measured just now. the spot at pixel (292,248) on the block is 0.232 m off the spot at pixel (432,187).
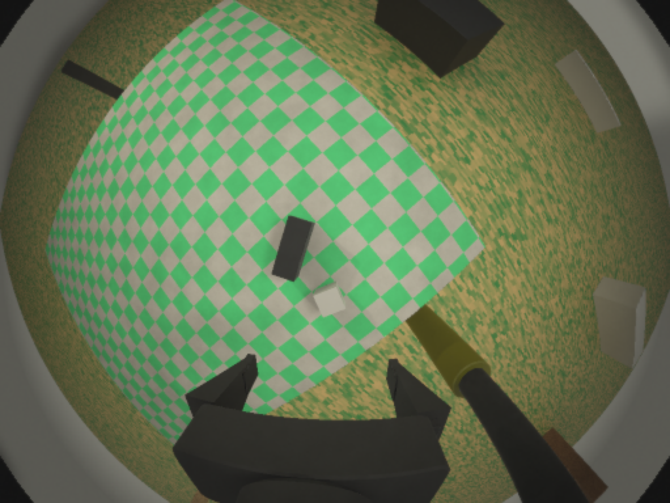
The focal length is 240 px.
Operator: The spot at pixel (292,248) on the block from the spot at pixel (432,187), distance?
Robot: 0.232 m
